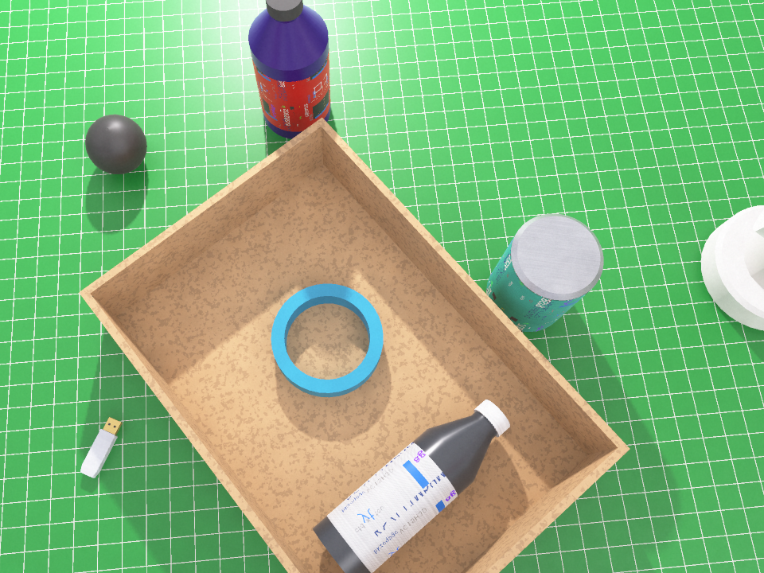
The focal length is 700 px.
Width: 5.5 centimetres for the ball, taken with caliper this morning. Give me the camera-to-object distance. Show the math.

Physical size = 5.5 cm (your figure)
Endpoints: (85, 144), (146, 144)
Apparent size = 146 − 85 = 61 px
Distance = focal length × physical size ÷ apparent size = 700 × 5.5 ÷ 61 = 63.1 cm
